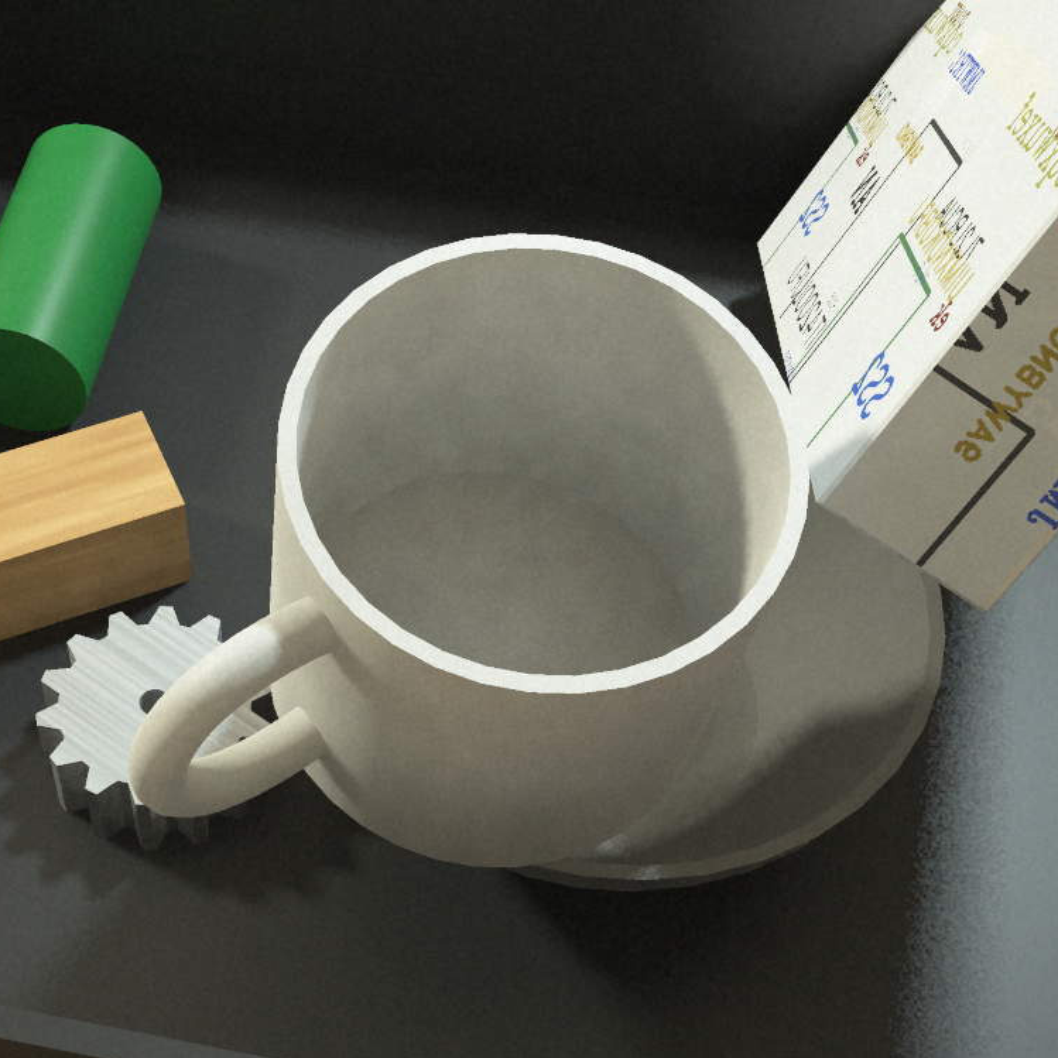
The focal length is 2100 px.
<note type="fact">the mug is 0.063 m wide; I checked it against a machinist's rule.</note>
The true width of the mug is 0.063 m.
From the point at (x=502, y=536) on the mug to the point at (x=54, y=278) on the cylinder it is 0.11 m.
